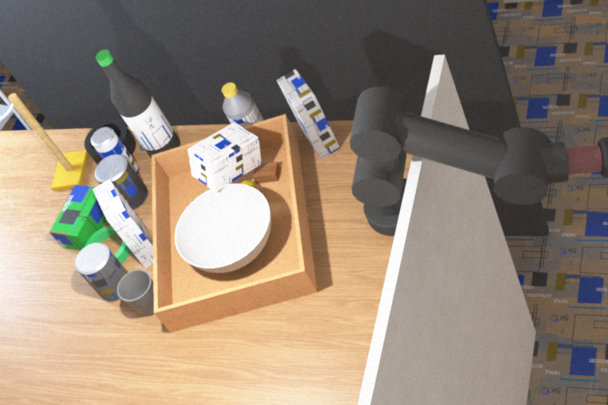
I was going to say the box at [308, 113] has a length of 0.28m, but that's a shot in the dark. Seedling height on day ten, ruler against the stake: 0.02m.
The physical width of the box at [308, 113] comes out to 0.05m.
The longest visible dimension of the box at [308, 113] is 0.19m.
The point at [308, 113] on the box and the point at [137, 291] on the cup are 0.49m apart.
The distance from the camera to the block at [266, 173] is 2.28m.
